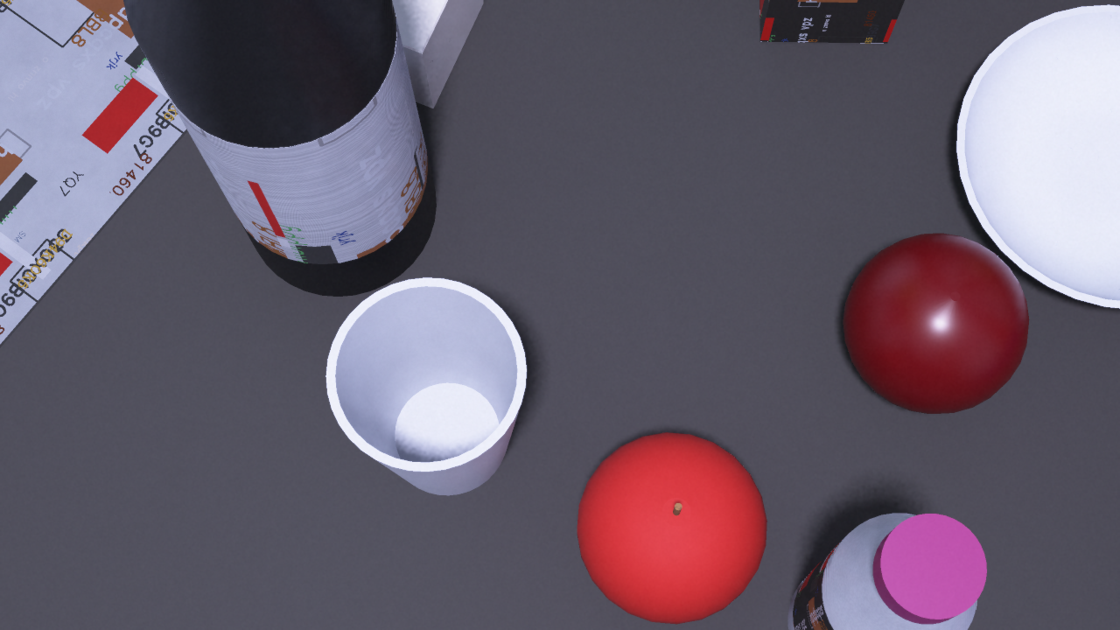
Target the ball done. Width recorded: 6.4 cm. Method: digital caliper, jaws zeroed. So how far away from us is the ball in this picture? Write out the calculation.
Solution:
Real size = 6.4 cm, as given
Opposite edges: (871, 387), (999, 259)
Size in pixels = sqrt((999 - 871)^2 + (387 - 259)^2) = 181 px
Focal length ≈ 1630 px
Depth = focal length * real size / size in pixels = 1630 * 6.4 / 181 = 57.6 cm
